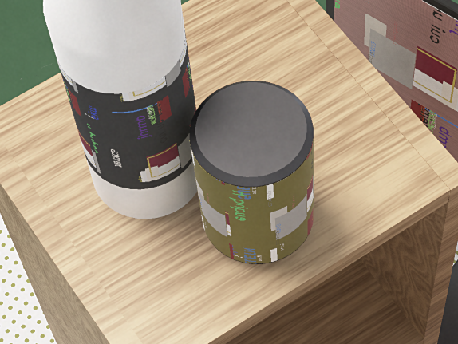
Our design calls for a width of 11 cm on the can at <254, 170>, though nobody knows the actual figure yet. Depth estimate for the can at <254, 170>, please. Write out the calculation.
True span: about 7.2 cm
Edges: (195, 173), (313, 171)
Span in the image = sqrt((313 - 195)^2 + (173 - 171)^2) = 118 px
Focal length: about 1360 px
Depth = focal length * true span / span in the image = 1360 * 7.2 / 118 = 83.0 cm
